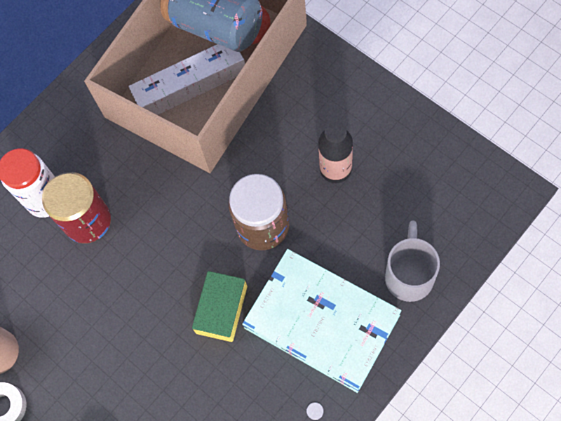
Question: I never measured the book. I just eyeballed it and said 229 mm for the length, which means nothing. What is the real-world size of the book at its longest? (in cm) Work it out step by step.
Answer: Depth ≈ 123.1 cm
Edge pixels: (264, 287), (379, 351)
Span in pixels = √((379 - 264)² + (351 - 287)²) = 132 px
Focal length ≈ 870 px
Actual span = depth × span in pixels / focal length = 123.1 × 132 / 870 = 18.7 cm
